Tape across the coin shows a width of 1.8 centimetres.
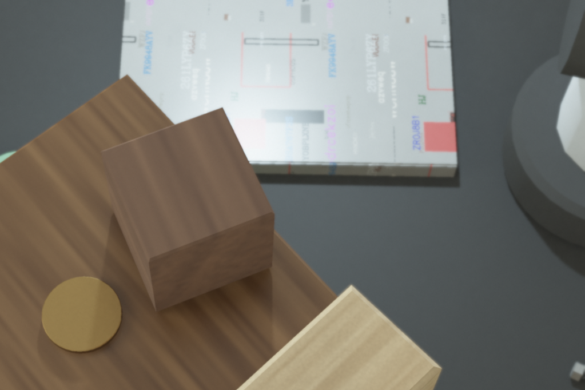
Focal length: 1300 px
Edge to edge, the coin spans 1.8 centimetres.
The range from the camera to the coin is 29.2 centimetres.
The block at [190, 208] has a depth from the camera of 27.4 centimetres.
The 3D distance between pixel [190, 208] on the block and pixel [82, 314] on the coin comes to 3.9 centimetres.
